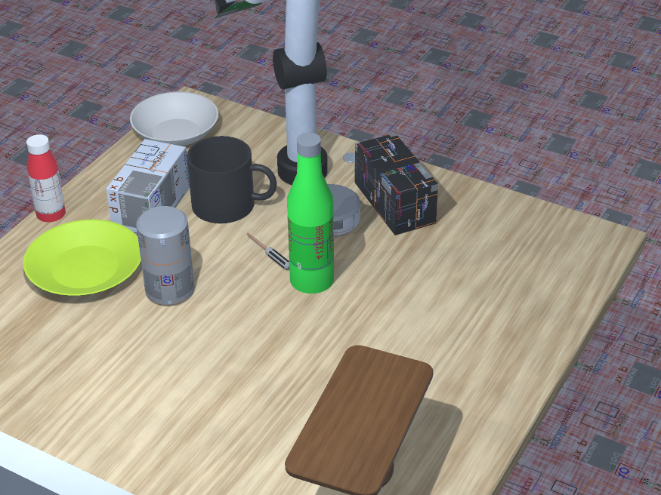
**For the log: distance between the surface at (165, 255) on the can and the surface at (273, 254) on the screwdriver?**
0.18 m

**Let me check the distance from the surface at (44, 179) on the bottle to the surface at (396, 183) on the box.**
0.49 m

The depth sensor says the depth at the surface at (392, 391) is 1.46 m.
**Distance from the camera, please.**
1.46 m

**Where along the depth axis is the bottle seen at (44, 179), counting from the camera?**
1.8 m

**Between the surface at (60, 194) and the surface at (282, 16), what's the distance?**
1.87 m

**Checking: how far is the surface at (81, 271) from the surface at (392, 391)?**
0.52 m

